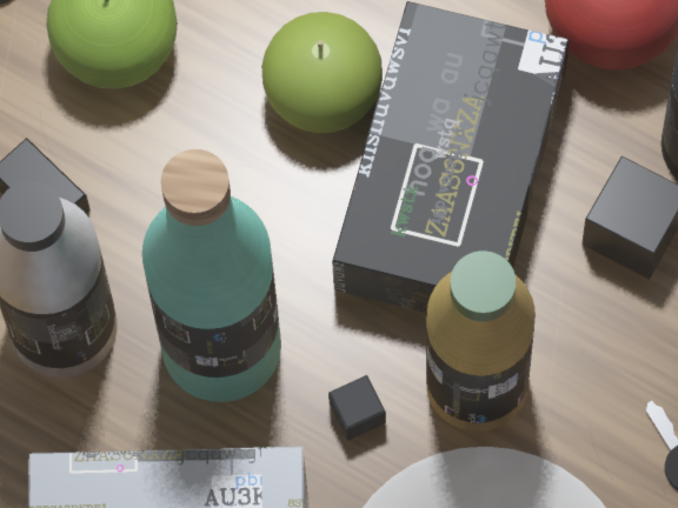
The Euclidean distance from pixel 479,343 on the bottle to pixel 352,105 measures 0.18 metres.
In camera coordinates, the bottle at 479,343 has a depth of 1.63 metres.
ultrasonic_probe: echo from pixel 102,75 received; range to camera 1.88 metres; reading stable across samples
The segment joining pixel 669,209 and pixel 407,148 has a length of 0.14 metres.
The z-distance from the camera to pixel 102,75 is 1.88 metres.
